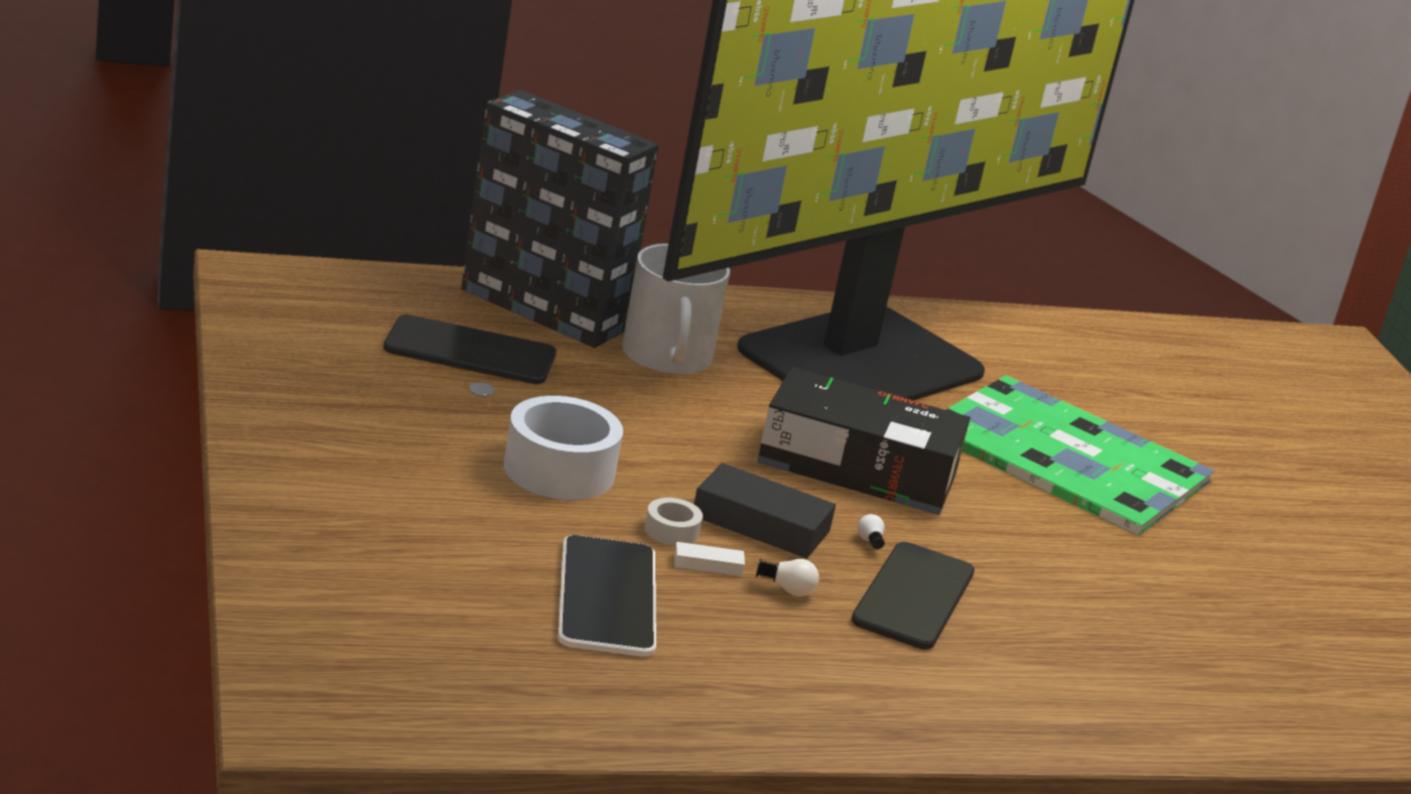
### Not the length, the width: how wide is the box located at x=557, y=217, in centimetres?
17

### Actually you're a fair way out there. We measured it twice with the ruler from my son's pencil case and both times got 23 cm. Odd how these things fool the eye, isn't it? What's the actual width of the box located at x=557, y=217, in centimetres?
23

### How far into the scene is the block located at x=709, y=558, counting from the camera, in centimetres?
256

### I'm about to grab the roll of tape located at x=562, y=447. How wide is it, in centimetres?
13

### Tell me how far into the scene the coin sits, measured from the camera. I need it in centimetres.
284

